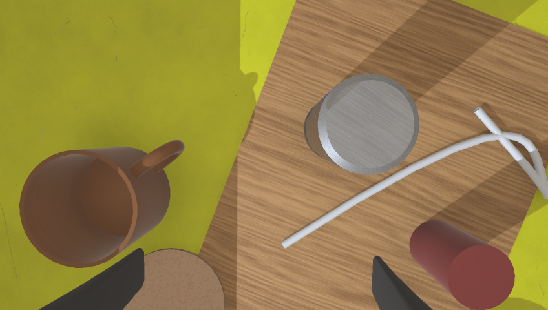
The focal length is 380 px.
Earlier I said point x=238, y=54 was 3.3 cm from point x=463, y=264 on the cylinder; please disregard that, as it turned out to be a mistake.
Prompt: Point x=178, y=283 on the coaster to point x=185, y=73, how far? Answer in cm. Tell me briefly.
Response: approx 18.4 cm

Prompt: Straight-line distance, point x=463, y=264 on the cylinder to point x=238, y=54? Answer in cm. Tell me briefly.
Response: Roughly 23.7 cm in a straight line.

